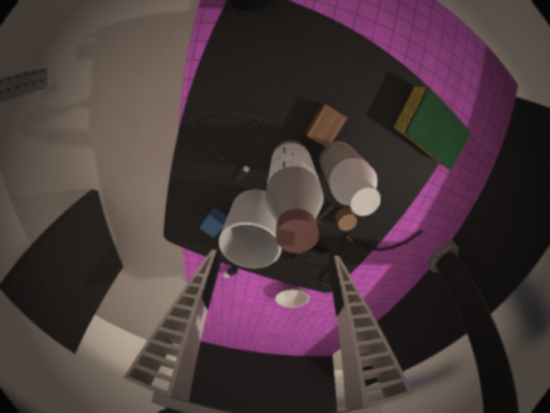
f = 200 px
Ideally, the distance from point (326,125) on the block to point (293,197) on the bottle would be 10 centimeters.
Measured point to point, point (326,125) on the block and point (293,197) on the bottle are 12.8 centimeters apart.
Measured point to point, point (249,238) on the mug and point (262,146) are 14.7 centimeters apart.
